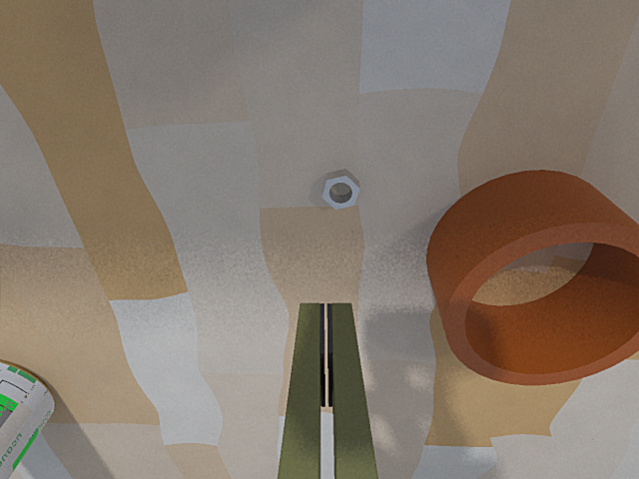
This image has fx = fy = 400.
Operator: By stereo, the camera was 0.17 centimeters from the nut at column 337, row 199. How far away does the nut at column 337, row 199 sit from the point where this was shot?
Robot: About 19.6 centimeters, going by the photo. Is 0.17 centimeters a typo?
